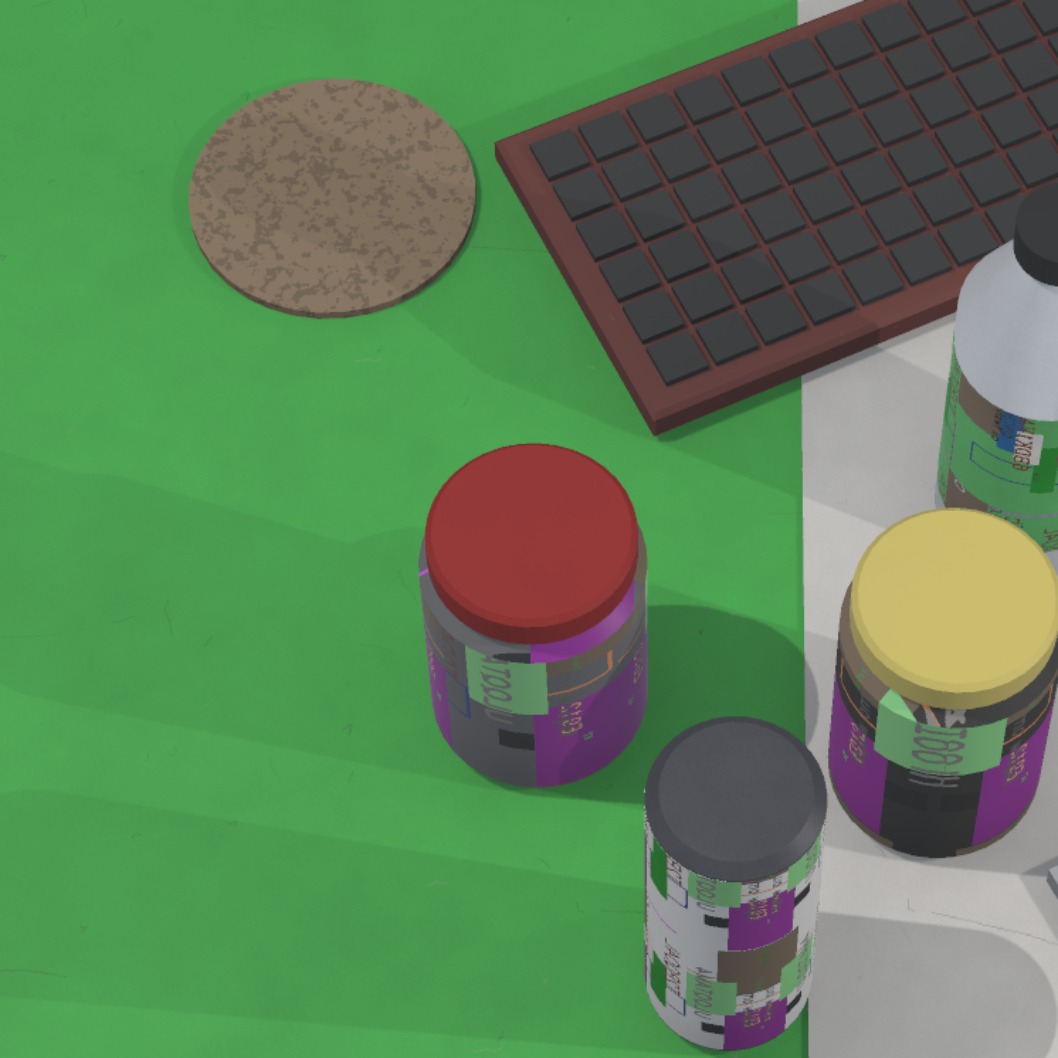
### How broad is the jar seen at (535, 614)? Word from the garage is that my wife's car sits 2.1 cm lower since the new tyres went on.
6.9 cm.

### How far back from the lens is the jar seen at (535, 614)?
118.2 cm.

